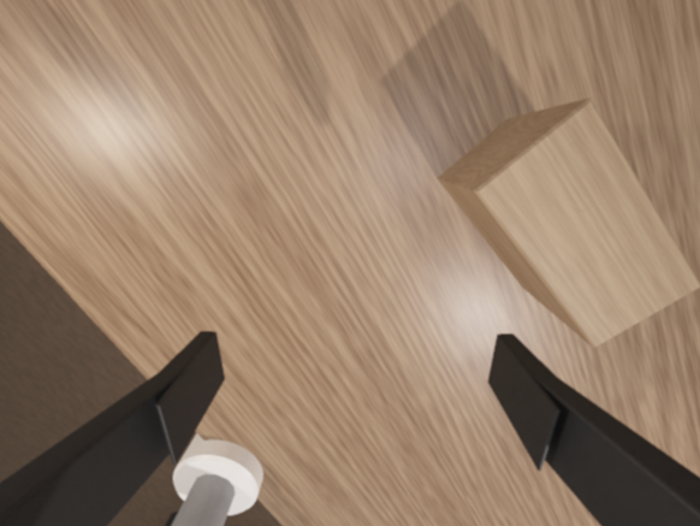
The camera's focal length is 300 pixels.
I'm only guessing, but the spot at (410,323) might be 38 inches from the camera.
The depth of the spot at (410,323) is 10.2 inches.
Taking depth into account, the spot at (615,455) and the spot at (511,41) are 8.8 inches apart.
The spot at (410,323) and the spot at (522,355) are 6.6 inches apart.
